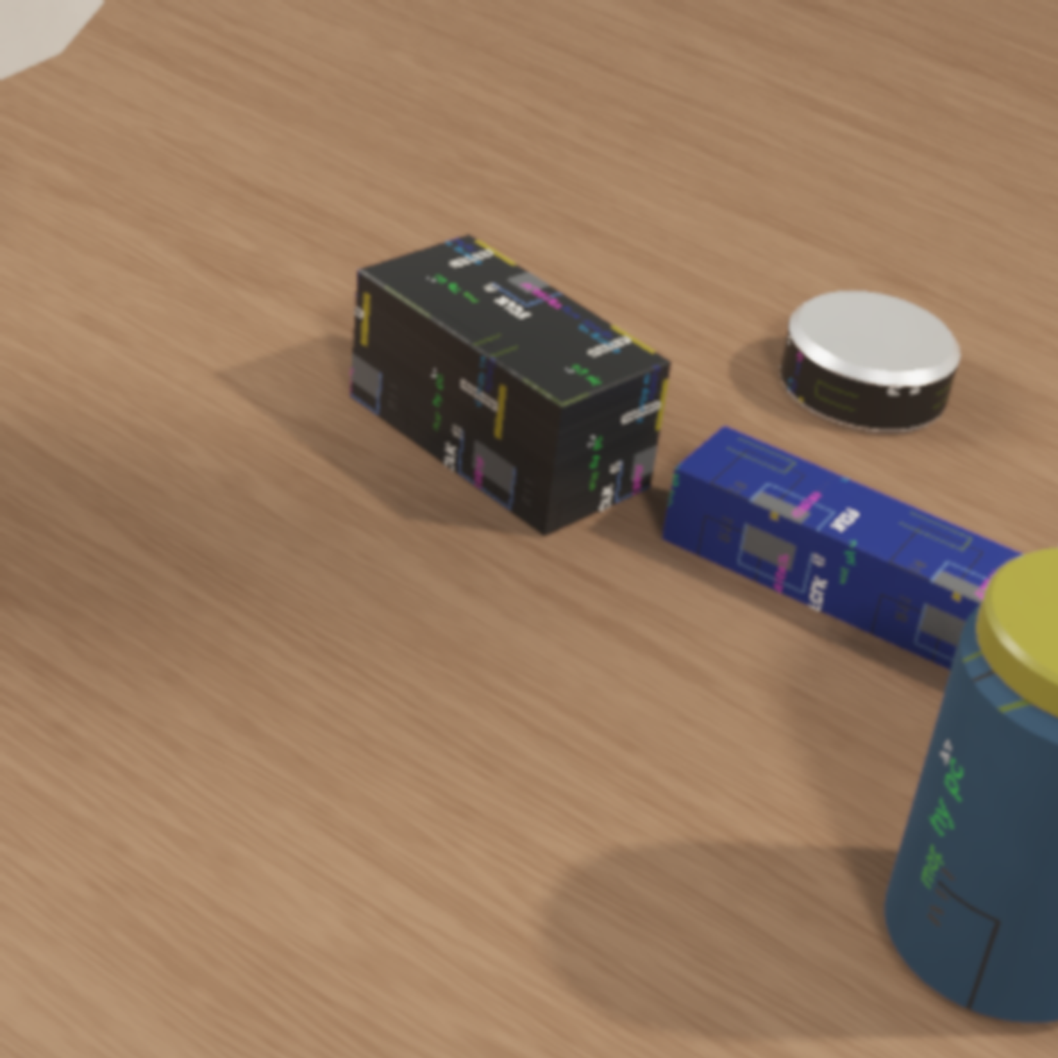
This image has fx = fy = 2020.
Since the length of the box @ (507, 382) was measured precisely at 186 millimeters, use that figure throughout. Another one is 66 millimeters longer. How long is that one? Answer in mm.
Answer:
252
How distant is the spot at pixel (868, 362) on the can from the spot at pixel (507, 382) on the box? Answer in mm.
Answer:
240
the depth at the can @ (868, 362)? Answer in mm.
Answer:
1166
